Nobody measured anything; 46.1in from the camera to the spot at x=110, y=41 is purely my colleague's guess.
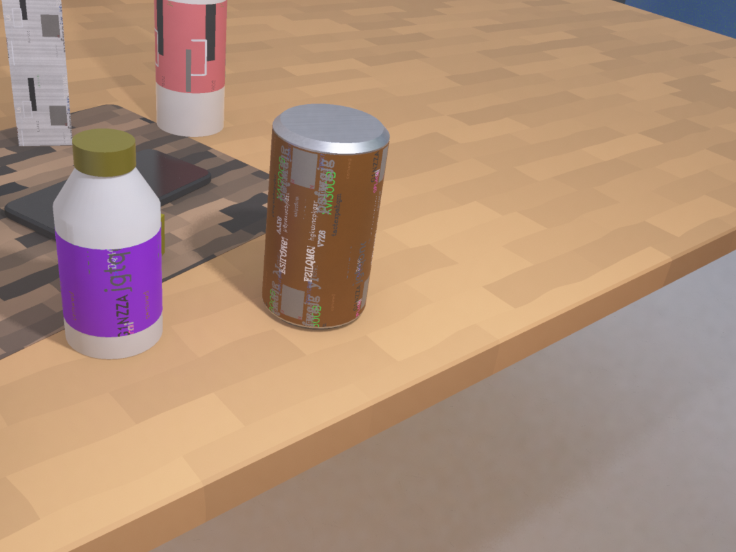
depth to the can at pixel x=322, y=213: 17.2in
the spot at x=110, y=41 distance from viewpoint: 35.6in
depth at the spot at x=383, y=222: 24.1in
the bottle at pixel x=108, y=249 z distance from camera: 15.7in
